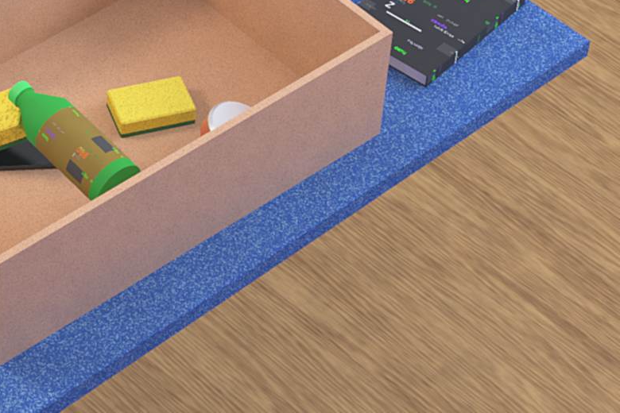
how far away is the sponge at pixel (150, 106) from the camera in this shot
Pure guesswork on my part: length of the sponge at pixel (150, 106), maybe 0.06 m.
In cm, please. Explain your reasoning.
Real size ≈ 10.3 cm
Edge pixels: (111, 115), (191, 99)
Apparent size = √((191 − 111)² + (115 − 99)²) = 82 px
Focal length ≈ 2590 px
Depth = focal length × real size ÷ apparent size = 2590 × 10.3 ÷ 82 = 325.3 cm
